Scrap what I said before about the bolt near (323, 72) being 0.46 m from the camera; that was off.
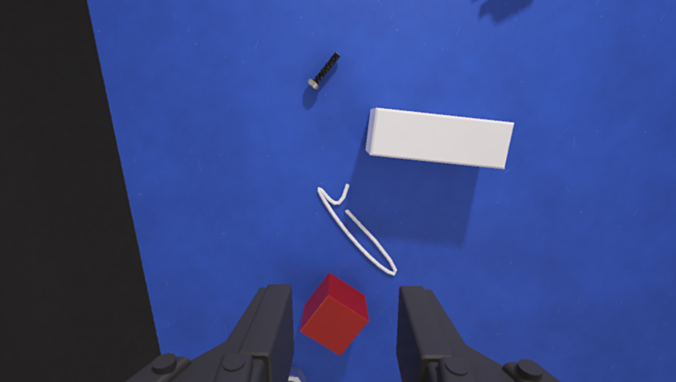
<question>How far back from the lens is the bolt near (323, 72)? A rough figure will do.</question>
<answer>roughly 0.26 m</answer>
